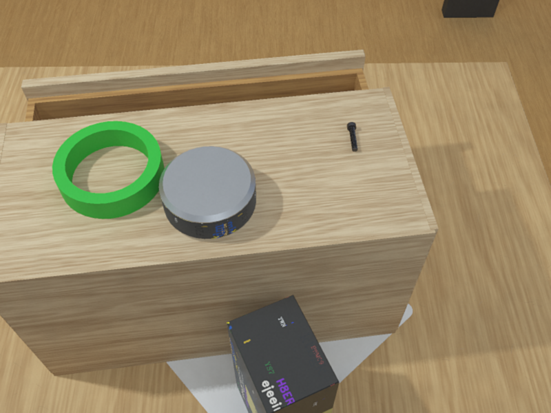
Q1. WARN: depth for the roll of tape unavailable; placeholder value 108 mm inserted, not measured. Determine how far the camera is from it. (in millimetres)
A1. 579

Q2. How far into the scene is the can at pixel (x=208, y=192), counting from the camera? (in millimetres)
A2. 514

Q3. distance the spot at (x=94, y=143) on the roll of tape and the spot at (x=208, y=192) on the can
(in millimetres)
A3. 143

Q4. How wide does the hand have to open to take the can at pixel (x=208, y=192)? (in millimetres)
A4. 83

